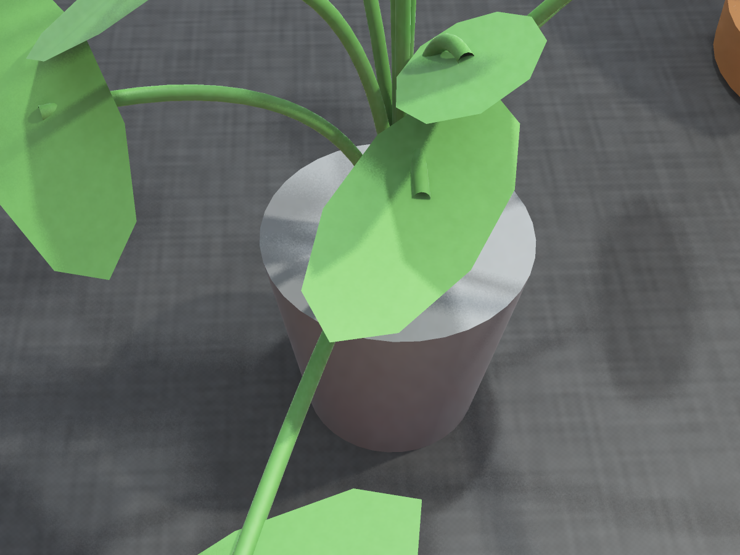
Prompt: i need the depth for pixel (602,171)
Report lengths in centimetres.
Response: approximately 48 centimeters

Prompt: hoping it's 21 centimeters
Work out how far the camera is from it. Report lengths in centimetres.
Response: approximately 48 centimeters

